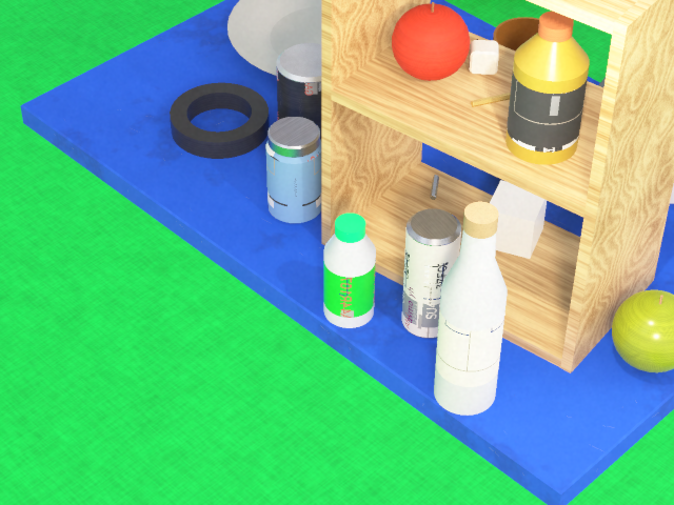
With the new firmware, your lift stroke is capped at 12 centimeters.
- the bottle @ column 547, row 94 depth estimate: 134 centimeters
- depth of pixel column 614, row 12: 123 centimeters
